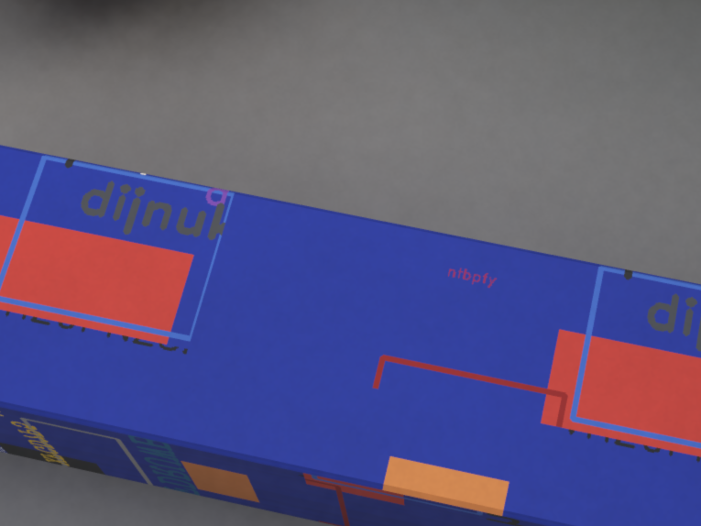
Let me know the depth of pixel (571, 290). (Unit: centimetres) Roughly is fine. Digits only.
24
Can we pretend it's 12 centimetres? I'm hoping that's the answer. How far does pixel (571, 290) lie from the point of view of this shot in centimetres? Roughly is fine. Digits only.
24
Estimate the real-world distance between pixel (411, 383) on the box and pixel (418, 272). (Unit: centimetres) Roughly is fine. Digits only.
2
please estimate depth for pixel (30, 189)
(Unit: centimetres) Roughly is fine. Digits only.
25
